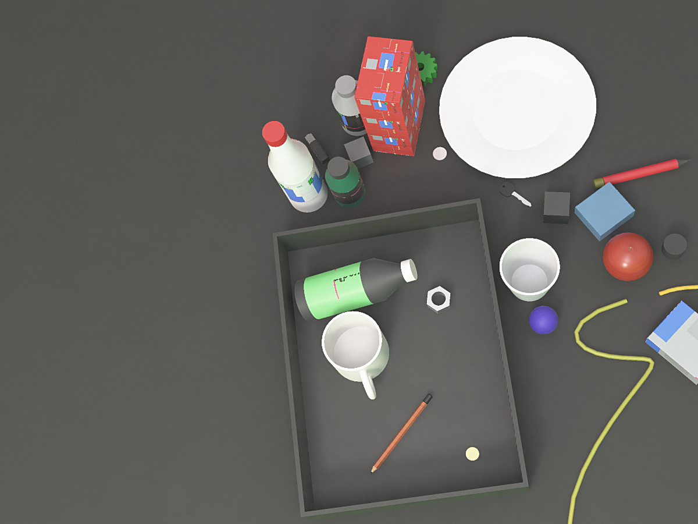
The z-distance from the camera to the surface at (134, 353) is 1.55 m.
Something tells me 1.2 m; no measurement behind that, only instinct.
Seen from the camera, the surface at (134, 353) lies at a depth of 1.55 m.
